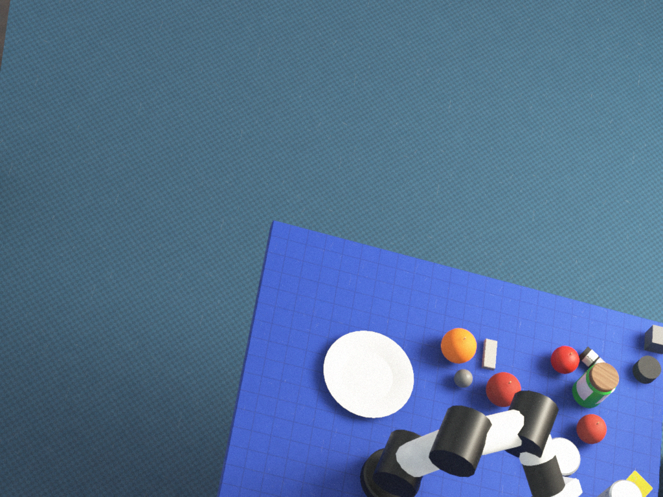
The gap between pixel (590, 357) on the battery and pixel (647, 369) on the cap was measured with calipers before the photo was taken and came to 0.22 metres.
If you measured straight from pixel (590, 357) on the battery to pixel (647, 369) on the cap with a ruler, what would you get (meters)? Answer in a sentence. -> The stated value is 0.22 m.
